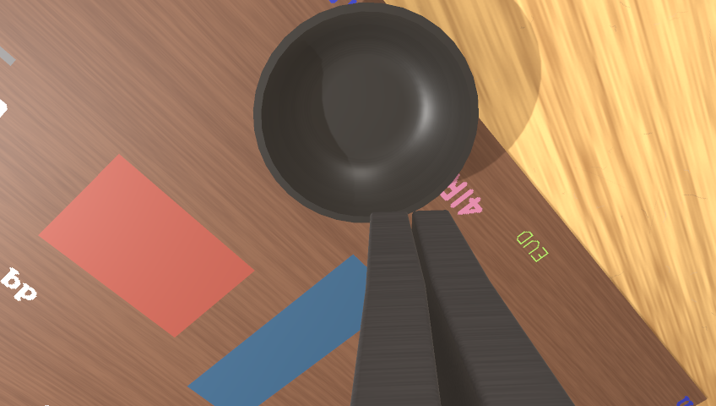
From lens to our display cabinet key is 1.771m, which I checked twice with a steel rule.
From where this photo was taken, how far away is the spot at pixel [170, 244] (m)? approx. 0.249m
